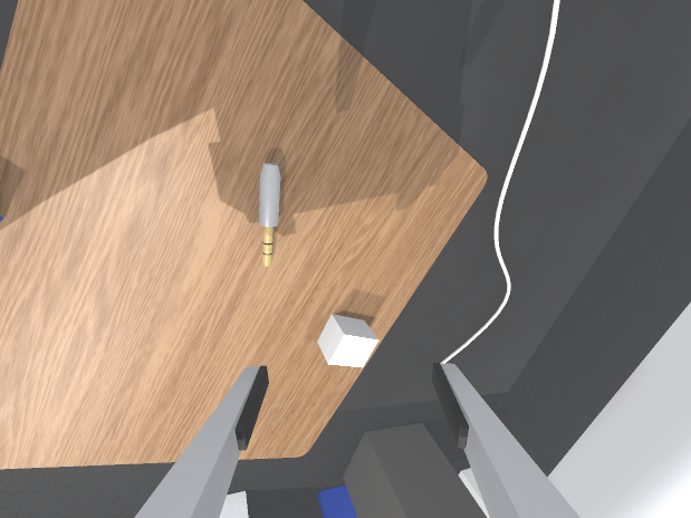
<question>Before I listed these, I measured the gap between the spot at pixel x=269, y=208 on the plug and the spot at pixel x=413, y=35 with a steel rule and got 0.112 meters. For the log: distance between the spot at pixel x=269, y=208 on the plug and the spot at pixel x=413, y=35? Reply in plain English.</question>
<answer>Using the given value, 0.112 meters.</answer>
